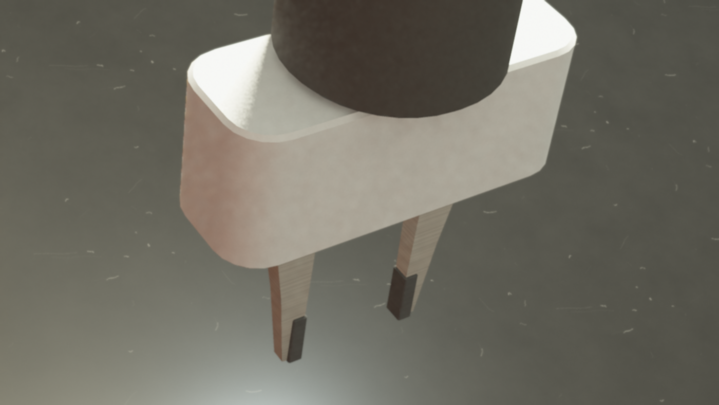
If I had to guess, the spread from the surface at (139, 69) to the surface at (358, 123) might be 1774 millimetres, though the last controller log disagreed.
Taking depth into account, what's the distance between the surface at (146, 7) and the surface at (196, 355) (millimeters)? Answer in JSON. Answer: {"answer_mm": 498}
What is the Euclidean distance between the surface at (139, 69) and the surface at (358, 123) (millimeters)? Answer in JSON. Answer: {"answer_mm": 1378}
